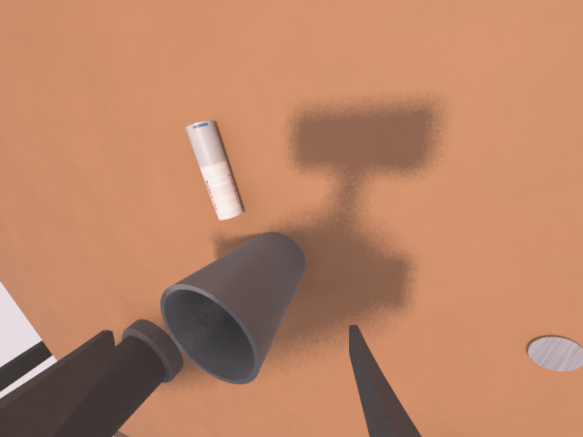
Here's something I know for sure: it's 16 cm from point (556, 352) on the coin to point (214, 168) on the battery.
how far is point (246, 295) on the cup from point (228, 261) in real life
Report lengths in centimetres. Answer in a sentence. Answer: The segment joining point (246, 295) on the cup and point (228, 261) has a length of 1.9 cm.
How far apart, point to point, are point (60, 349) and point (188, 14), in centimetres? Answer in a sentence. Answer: The Euclidean distance from point (60, 349) to point (188, 14) measures 54.2 cm.
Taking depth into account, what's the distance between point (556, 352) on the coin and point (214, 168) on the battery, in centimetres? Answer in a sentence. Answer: The segment joining point (556, 352) on the coin and point (214, 168) on the battery has a length of 16 cm.
